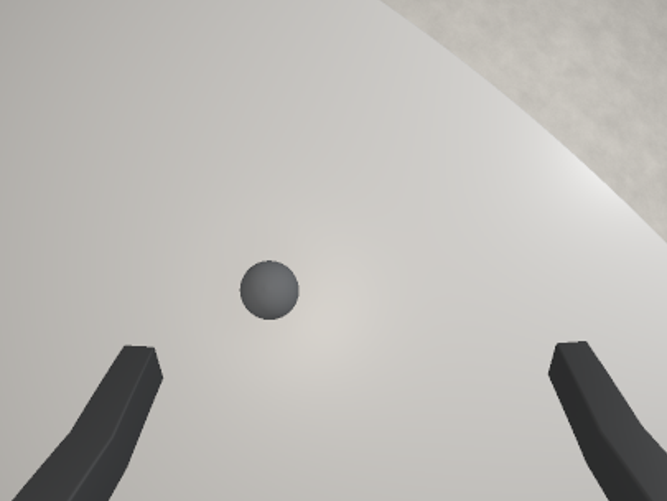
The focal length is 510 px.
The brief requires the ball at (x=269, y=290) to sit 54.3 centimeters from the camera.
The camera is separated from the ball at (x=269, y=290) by 32 centimeters.
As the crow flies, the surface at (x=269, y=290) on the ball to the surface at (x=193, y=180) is 11.2 centimeters.
